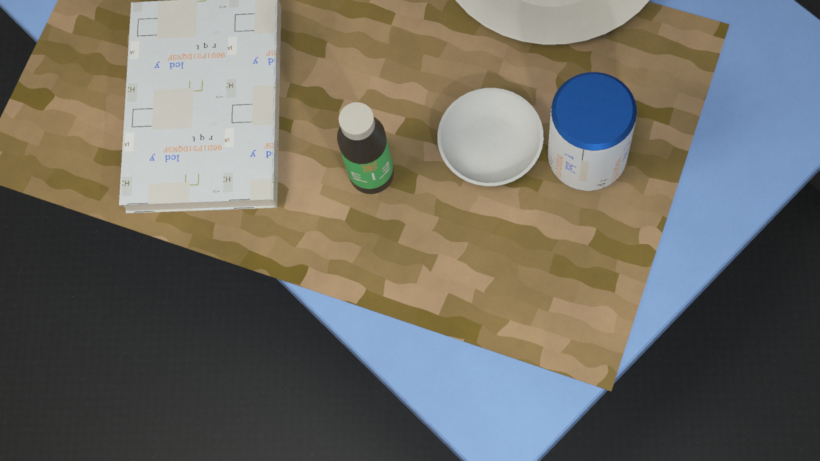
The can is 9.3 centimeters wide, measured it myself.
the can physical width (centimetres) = 9.3
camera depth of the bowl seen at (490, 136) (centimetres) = 164.1
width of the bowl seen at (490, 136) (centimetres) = 13
